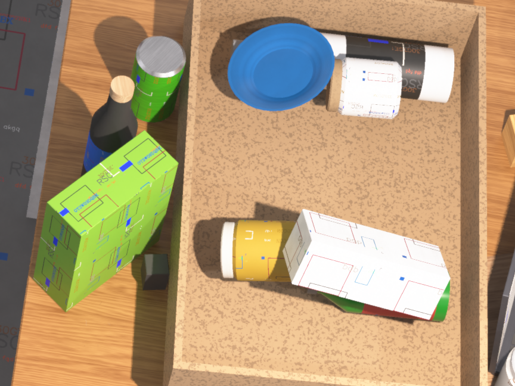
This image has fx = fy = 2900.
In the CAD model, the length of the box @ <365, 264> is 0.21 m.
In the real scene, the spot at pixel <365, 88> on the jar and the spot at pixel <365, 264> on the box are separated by 0.32 m, point to point.
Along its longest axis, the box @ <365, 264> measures 0.21 m.
